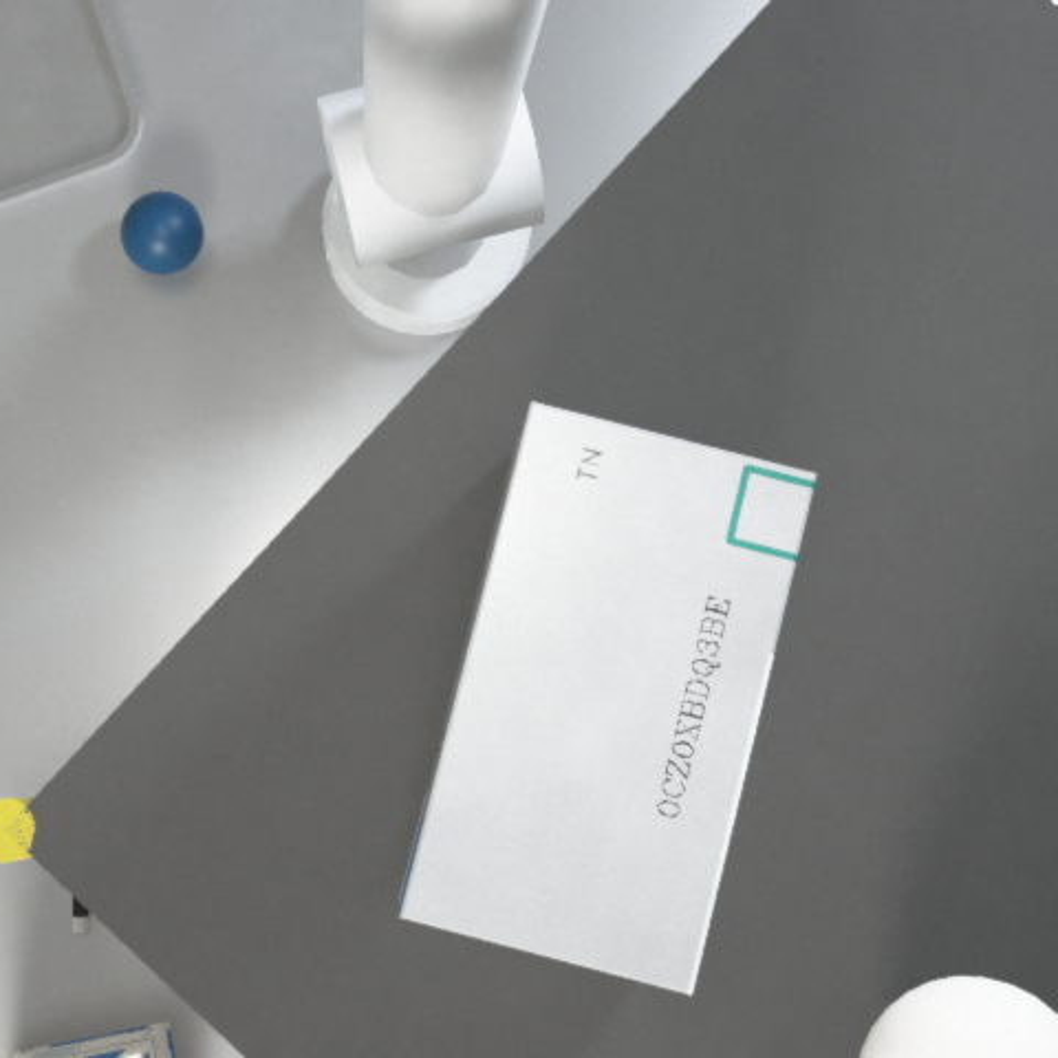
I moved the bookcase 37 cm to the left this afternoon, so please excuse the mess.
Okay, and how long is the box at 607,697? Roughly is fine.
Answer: 12 cm.
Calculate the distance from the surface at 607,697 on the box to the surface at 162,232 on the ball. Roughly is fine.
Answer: 64 cm.
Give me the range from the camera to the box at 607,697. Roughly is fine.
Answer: 50 cm.
